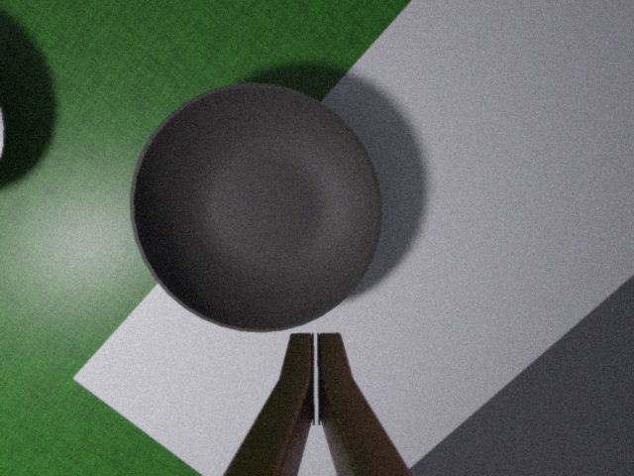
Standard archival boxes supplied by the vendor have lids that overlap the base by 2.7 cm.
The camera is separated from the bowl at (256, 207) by 33.3 cm.
